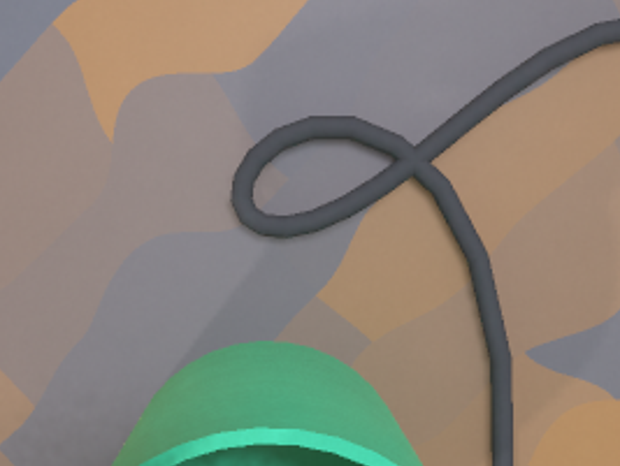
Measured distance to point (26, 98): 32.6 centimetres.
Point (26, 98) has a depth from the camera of 32.6 centimetres.
